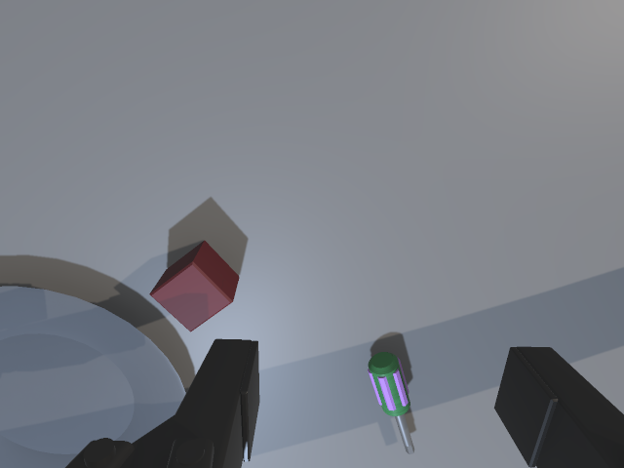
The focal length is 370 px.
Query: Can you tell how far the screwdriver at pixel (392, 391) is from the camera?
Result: Measured from the camera, the screwdriver at pixel (392, 391) is 24.8 cm away.
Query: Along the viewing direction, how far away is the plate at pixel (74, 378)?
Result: The camera depth at the plate at pixel (74, 378) is 25 cm.
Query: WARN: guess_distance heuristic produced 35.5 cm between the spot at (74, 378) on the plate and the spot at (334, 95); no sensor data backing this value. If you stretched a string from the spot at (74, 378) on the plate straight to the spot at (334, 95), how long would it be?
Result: As the crow flies, the spot at (74, 378) on the plate to the spot at (334, 95) is 25 cm.
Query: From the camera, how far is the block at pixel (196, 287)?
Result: The camera depth at the block at pixel (196, 287) is 19.9 cm.
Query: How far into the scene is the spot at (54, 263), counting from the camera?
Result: The distance from the camera to the spot at (54, 263) is 22.3 cm.
